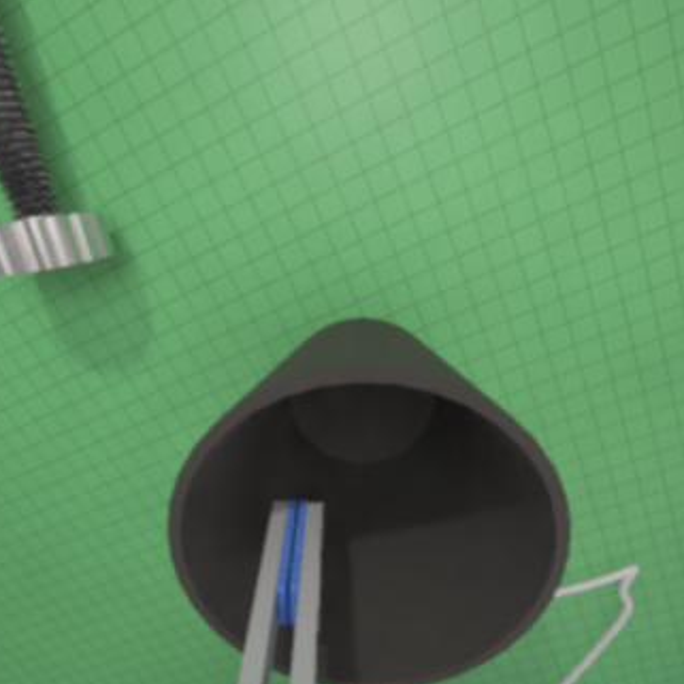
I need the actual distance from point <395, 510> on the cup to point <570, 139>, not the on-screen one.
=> Around 132 millimetres, point to point.
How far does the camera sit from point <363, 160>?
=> I'd estimate 171 millimetres.
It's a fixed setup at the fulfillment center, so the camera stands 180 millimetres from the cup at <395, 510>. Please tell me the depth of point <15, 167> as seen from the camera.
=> 161 millimetres from the camera.
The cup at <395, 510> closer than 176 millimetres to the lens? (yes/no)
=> No.
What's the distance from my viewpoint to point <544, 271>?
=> 191 millimetres from the camera.
